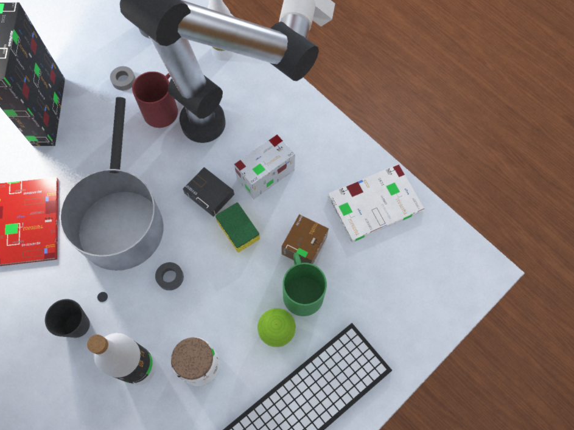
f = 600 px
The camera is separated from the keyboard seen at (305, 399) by 4 feet.
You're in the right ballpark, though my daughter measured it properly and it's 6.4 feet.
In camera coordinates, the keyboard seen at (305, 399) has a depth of 6.4 feet.
